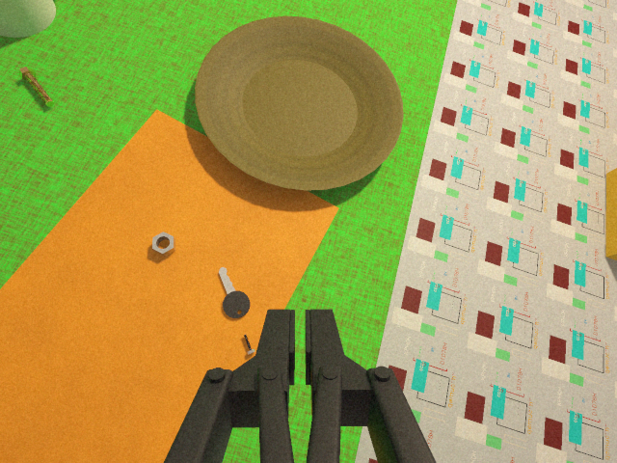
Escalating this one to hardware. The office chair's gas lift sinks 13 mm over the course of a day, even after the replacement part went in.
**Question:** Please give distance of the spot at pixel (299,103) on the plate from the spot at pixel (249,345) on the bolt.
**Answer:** About 277 mm.

